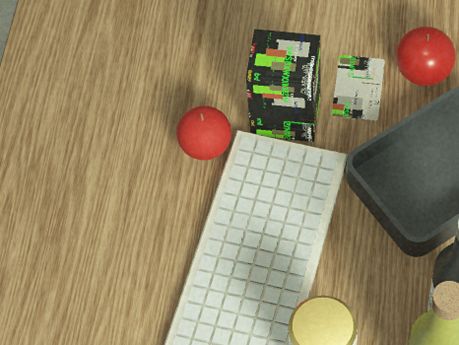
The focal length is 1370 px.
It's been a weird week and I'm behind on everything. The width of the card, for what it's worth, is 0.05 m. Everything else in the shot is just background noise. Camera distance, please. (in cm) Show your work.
Actual span ≈ 5.0 cm (your figure)
Opposite edges: (335, 85), (381, 90)
Span in the image = √((381 − 335)² + (90 − 85)²) = 46 px
Distance from the camera = focal length × actual span / span in the image = 1370 × 5.0 / 46 = 148.9 cm
